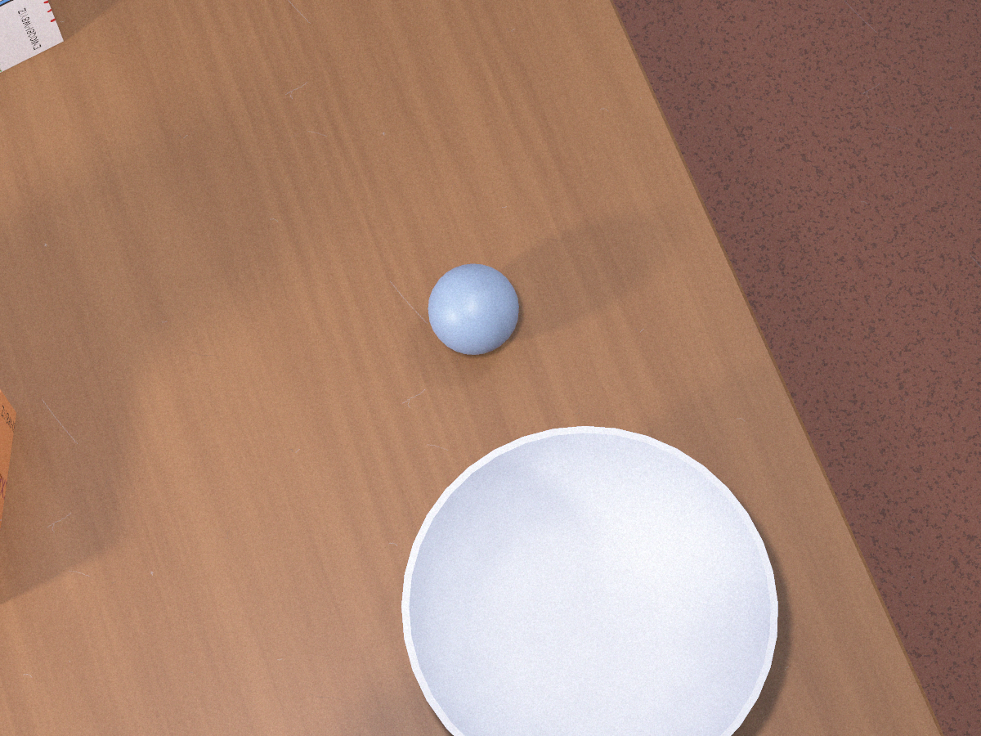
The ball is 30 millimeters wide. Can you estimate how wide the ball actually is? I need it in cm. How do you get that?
Real span ≈ 3.0 cm (as stated)
There's nothing to calculate: the width is 3.0 cm.
